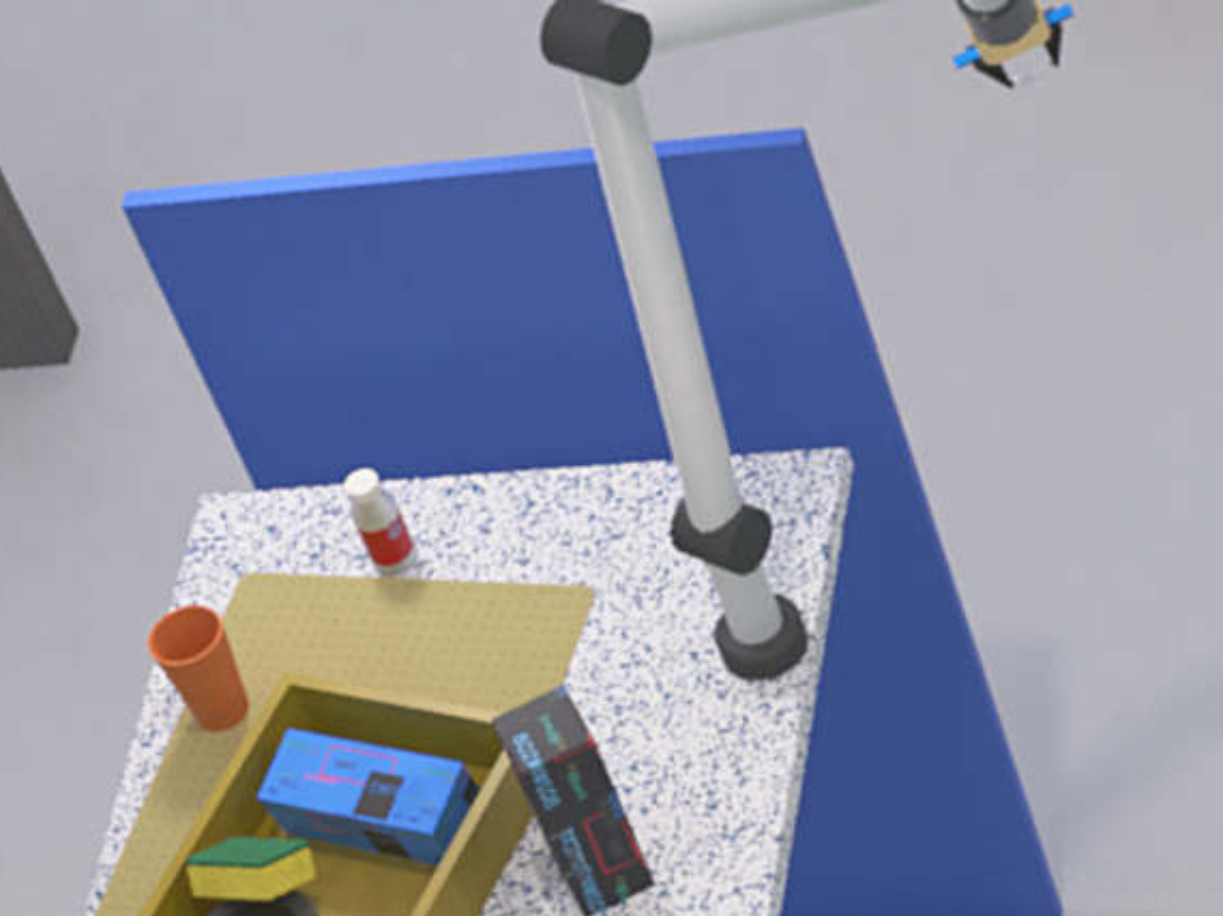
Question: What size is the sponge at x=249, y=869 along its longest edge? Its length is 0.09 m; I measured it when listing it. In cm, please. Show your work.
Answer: Physical span = 9.0 cm (as stated)
No estimate is needed, so the answer is 9.0 cm.
